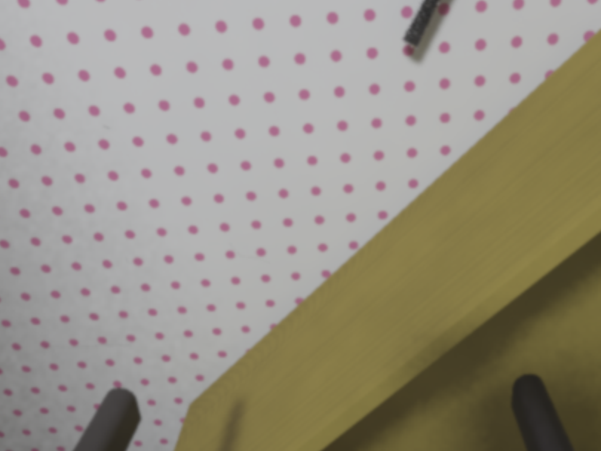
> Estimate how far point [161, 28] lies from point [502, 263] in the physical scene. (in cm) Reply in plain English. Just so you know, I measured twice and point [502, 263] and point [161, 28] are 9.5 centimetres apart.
The direct distance between point [502, 263] and point [161, 28] works out to 9.5 centimetres.
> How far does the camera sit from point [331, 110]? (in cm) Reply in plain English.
Point [331, 110] sits 14.1 centimetres from the camera.
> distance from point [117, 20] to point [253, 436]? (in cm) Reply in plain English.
The vector from point [117, 20] to point [253, 436] has a length of 10.2 centimetres.
